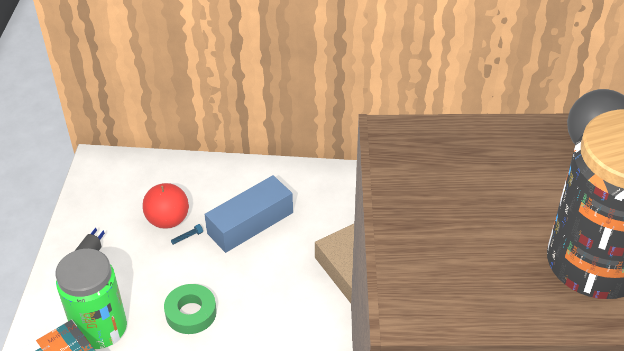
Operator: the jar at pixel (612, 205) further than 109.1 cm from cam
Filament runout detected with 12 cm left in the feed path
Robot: No
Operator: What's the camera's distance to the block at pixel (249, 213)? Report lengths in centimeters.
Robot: 129.8 cm
